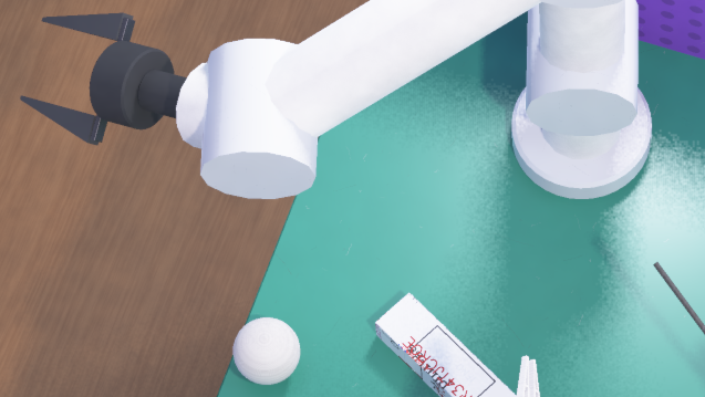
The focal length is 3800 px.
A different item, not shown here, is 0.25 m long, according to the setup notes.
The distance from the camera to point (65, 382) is 4.7 m.
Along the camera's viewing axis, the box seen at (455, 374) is 3.8 m out.
